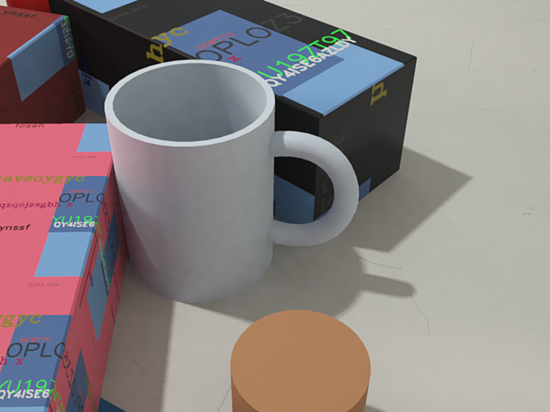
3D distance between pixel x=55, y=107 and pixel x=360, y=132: 176mm
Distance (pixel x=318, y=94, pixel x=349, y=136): 26mm
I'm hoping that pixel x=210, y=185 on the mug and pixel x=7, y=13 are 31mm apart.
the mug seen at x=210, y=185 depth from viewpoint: 255mm
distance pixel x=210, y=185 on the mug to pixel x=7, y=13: 198mm
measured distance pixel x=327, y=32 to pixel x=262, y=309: 147mm
